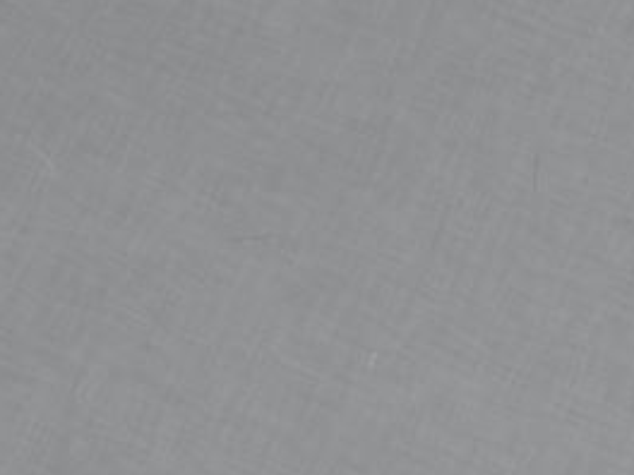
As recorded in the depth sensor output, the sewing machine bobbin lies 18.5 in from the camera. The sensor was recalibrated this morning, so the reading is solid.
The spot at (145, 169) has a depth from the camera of 21.7 in.
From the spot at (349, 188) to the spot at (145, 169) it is 2.8 in.
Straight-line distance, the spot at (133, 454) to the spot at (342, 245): 3.9 in.
